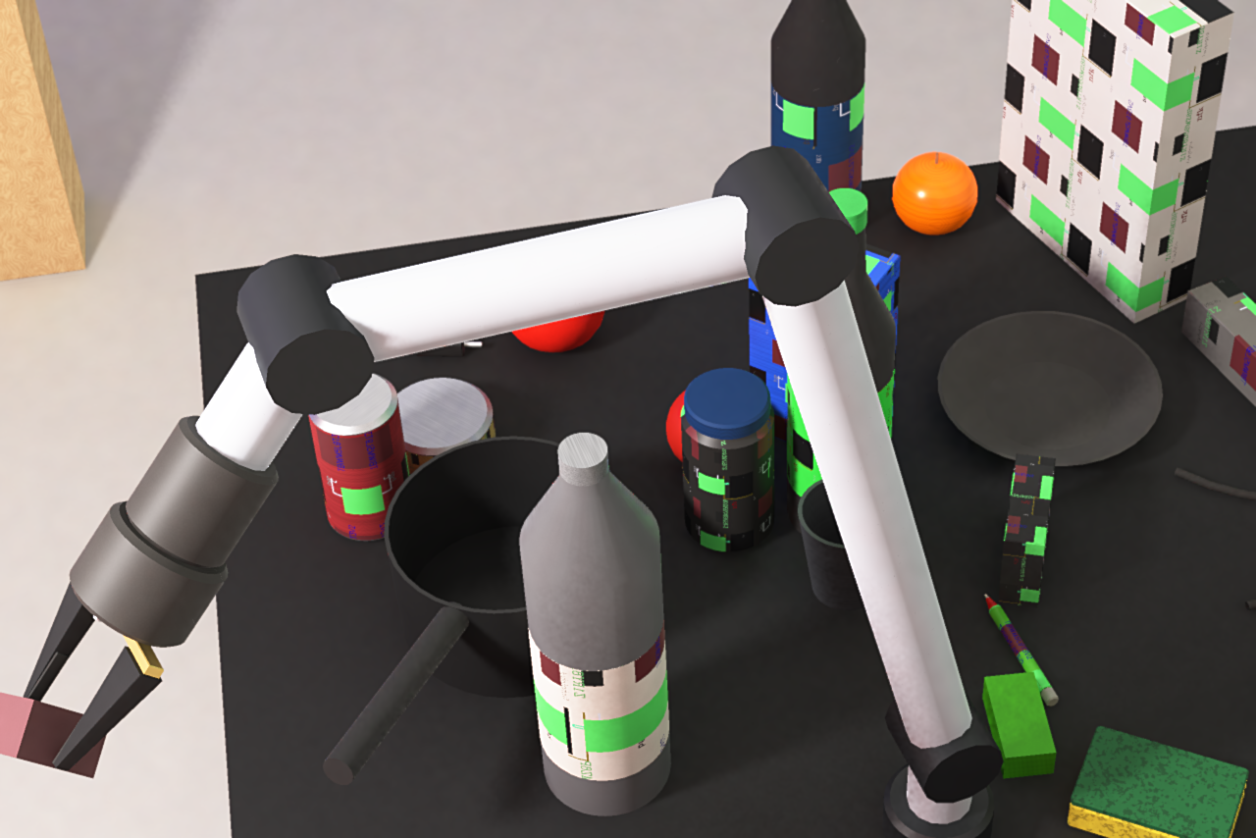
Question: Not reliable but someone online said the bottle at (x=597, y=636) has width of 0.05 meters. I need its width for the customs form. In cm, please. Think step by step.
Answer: Depth ≈ 158.3 cm
Endpoints: (528, 629), (664, 619)
Size in the image = sqrt((664 - 528)^2 + (629 - 619)^2) = 136 px
Focal length ≈ 2490 px
True size = depth * size in the image / focal length = 158.3 * 136 / 2490 = 8.6 cm
